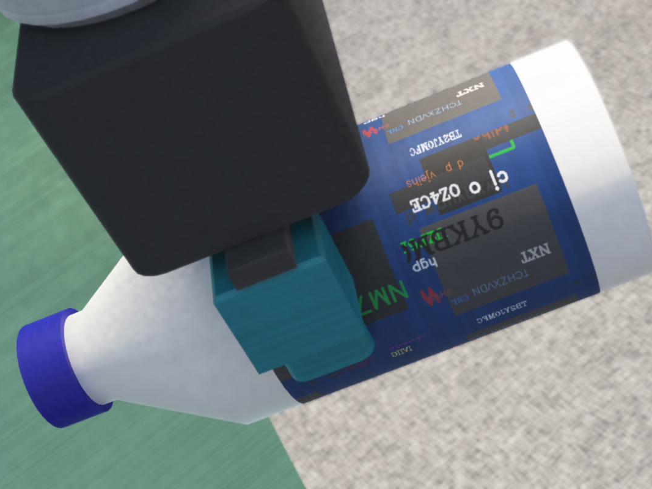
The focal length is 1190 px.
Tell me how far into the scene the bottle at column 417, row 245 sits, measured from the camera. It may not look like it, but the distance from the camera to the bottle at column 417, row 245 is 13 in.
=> It's 13 in away.
